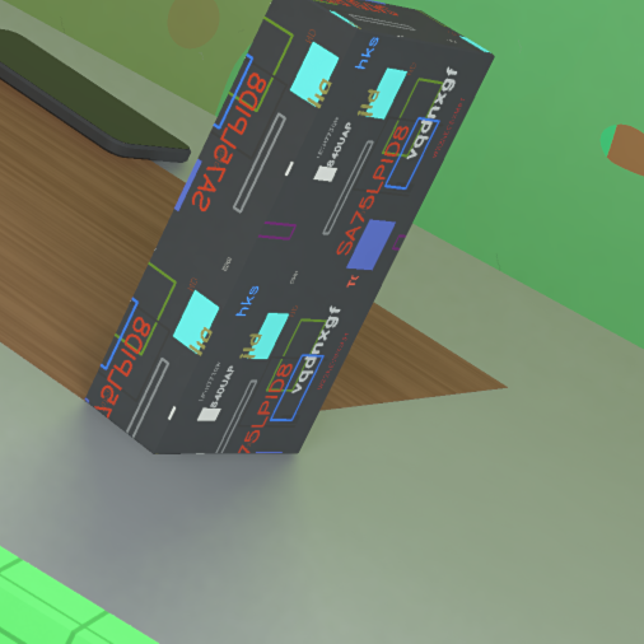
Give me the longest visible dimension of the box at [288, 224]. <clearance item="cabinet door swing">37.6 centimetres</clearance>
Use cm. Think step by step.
Distance from the camera ≈ 117.2 cm
Endpoints: (173, 453), (394, 5)
Size in pixels = √((394 - 173)² + (453 - 5)²) = 500 px
Focal length ≈ 2980 px
Real size = distance from the camera × size in pixels / focal length = 117.2 × 500 / 2980 = 19.7 cm
